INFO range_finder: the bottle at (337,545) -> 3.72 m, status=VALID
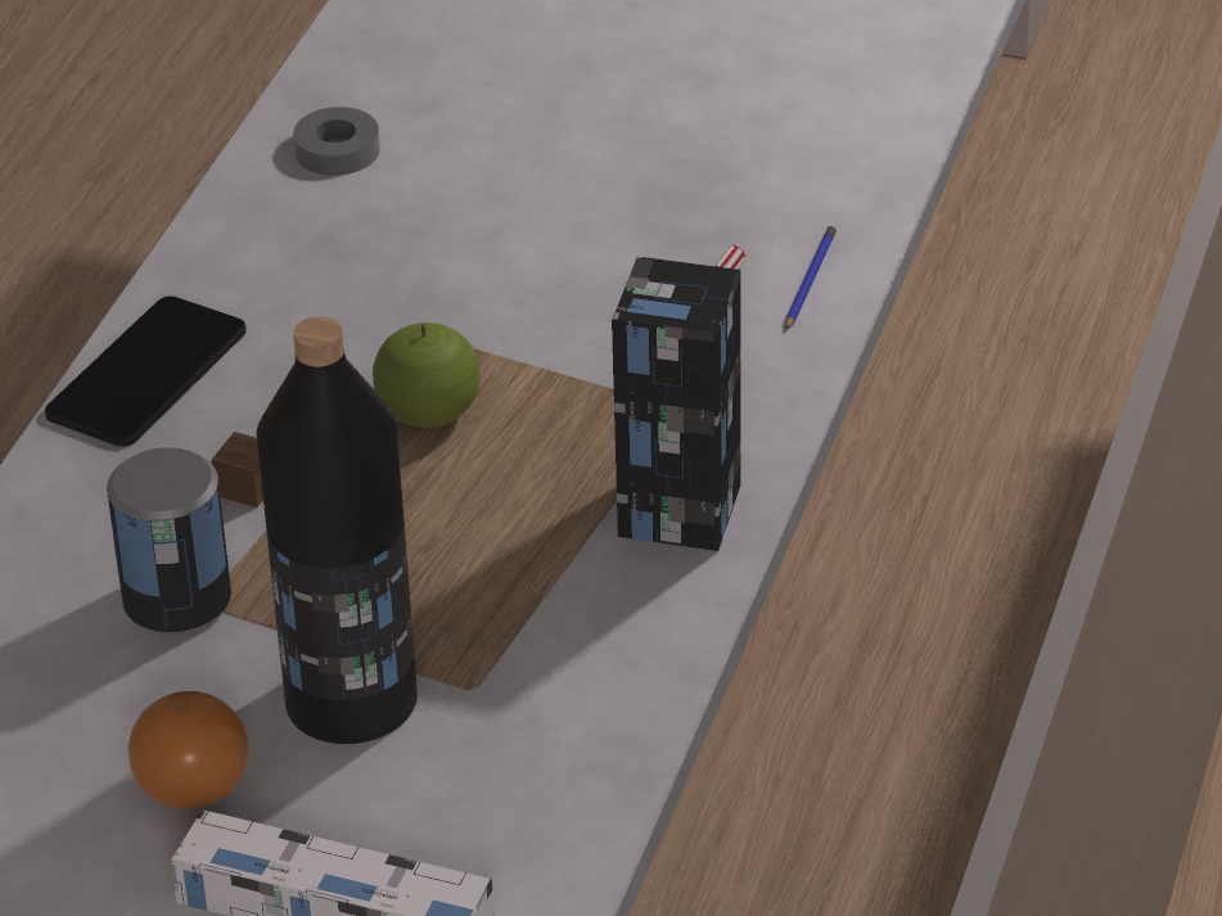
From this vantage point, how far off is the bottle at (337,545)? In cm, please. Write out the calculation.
Distance ≈ 372.0 cm (your figure)
So the depth is 372.0 cm.
